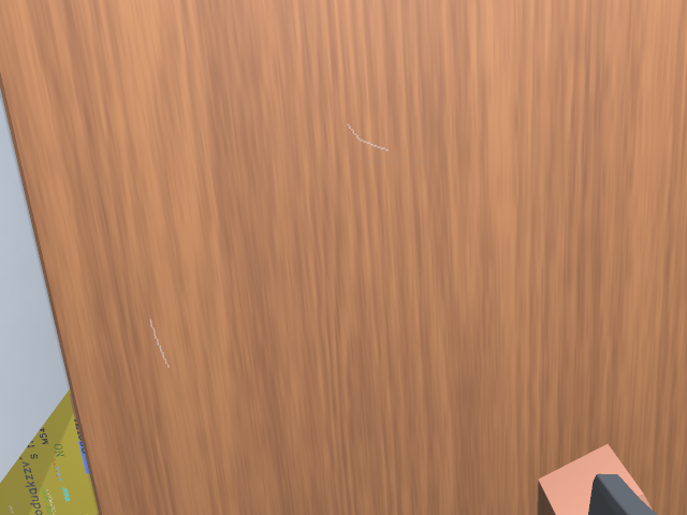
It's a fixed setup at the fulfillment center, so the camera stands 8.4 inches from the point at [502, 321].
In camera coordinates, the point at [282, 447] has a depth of 8.9 inches.
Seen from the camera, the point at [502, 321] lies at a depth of 8.4 inches.
